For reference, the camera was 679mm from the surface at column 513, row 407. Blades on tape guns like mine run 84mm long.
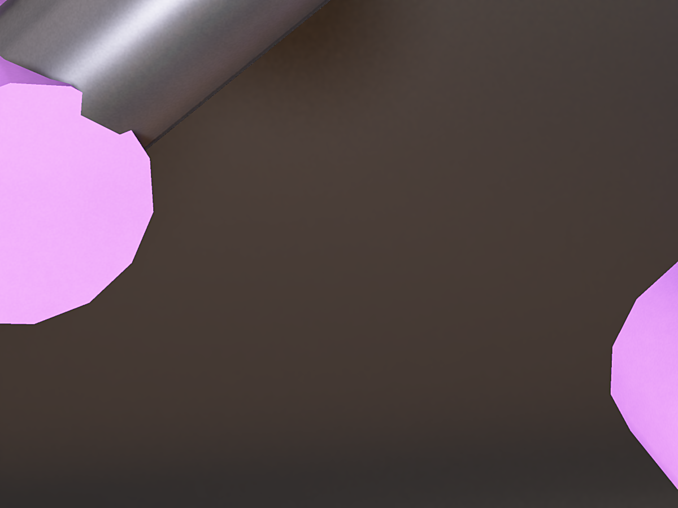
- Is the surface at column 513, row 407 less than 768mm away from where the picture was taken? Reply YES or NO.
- YES
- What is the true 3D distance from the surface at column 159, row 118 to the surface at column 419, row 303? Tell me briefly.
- Straight line: 202mm.
